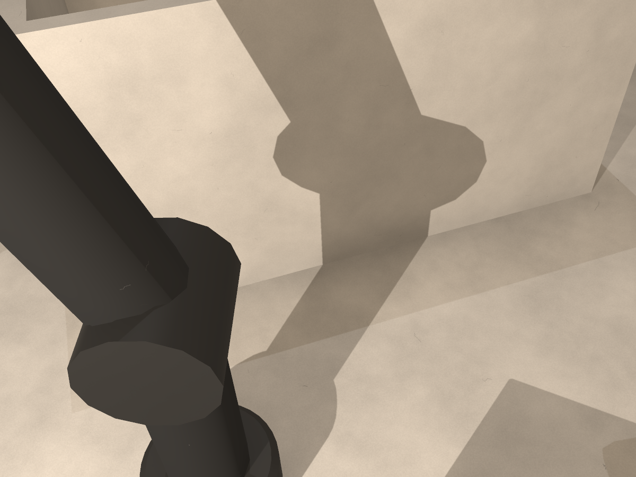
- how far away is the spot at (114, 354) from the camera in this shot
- The camera is 8.9 inches from the spot at (114, 354).
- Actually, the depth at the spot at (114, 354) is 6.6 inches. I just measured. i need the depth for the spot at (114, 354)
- 6.6 inches, as you mentioned.
